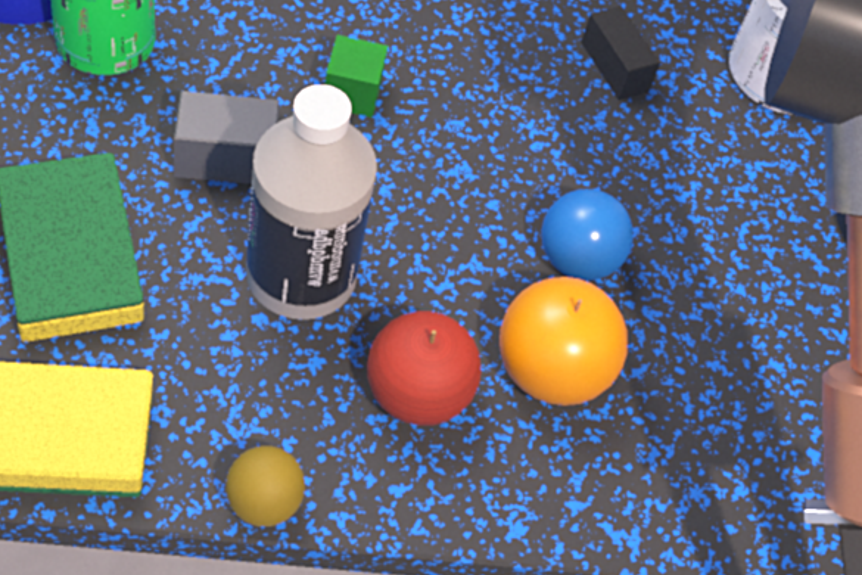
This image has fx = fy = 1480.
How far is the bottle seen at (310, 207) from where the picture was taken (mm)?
about 803 mm
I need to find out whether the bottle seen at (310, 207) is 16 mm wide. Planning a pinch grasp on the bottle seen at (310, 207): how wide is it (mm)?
about 66 mm
